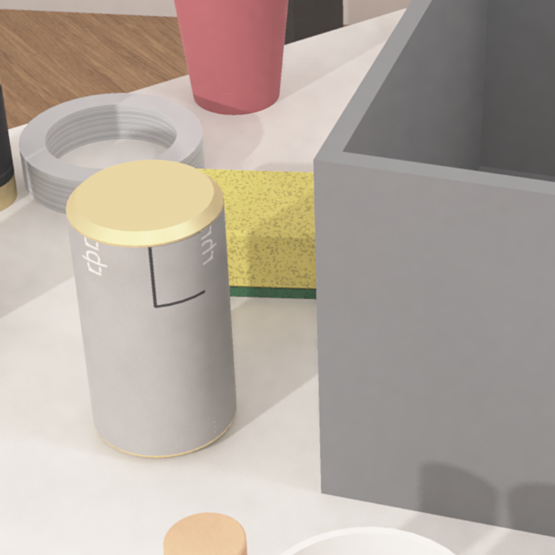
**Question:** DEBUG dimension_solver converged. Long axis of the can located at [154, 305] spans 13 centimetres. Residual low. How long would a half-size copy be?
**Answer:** It works out to 6.5 centimetres.

